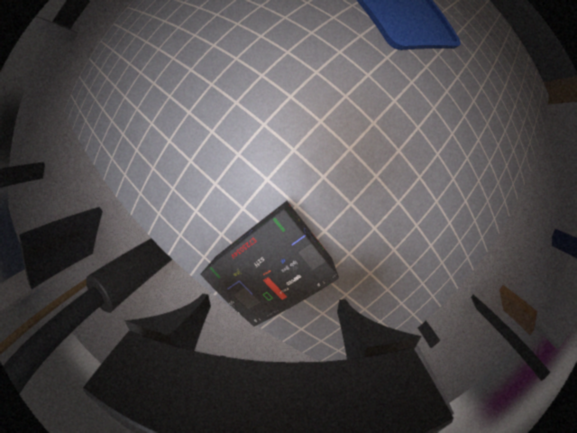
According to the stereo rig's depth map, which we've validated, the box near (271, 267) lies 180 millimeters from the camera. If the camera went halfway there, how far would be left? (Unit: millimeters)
90 millimeters.
